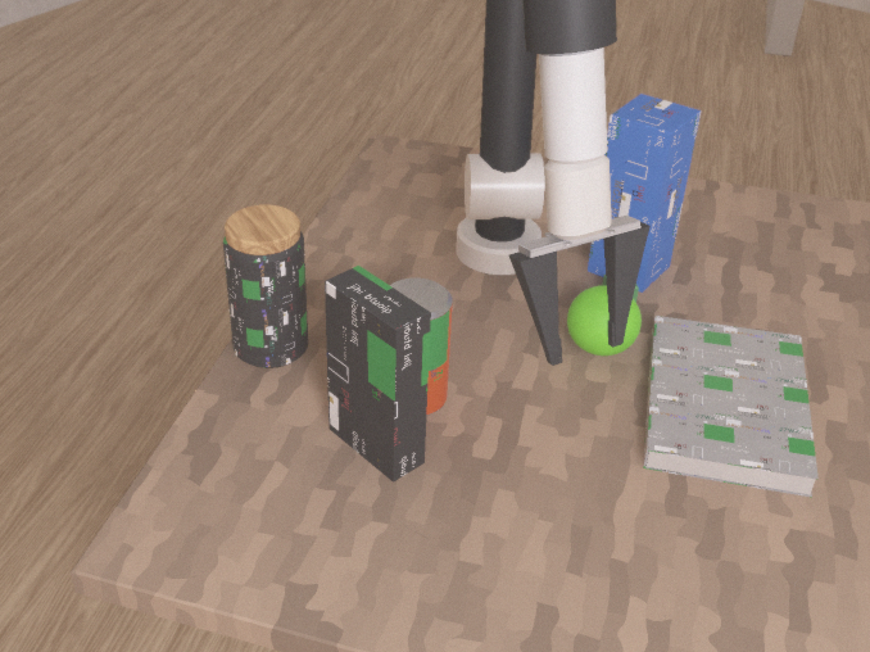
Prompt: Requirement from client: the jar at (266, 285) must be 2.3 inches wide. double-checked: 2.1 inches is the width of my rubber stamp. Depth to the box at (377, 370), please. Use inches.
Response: about 35 inches

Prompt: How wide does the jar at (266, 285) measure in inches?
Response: about 2.9 inches

